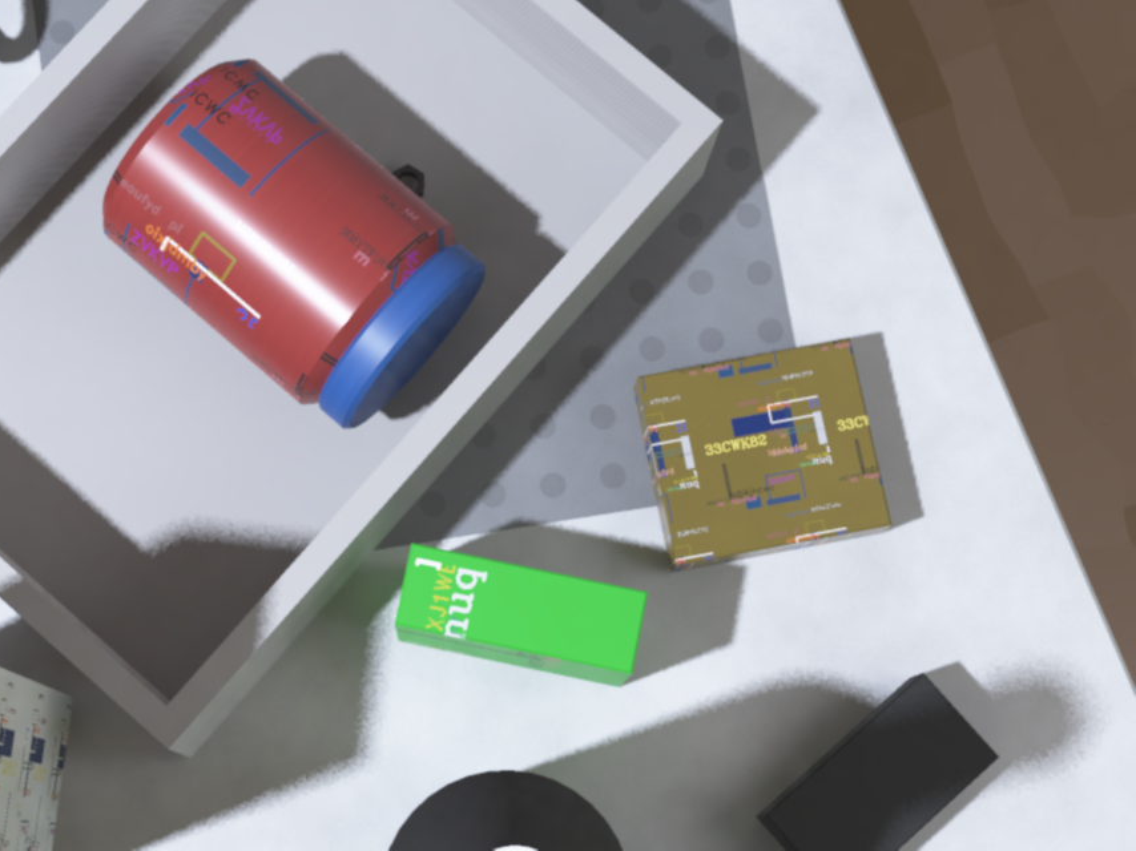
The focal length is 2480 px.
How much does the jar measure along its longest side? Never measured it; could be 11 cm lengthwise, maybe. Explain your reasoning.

Depth ≈ 90.7 cm
Edge pixels: (150, 121), (428, 359)
Size in pixels = √((428 − 150)² + (359 − 121)²) = 366 px
True size = depth × size in pixels ÷ focal length = 90.7 × 366 ÷ 2480 = 13.4 cm
